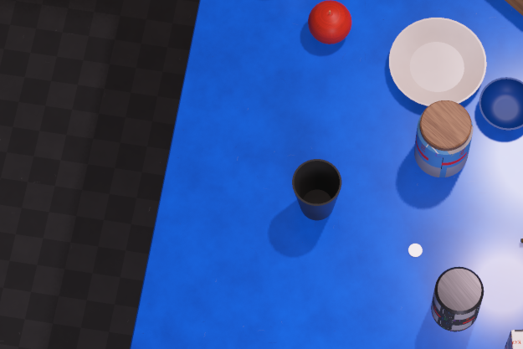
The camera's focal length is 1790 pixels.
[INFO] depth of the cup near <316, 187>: 2.86 m
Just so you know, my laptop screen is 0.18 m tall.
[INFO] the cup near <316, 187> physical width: 0.07 m
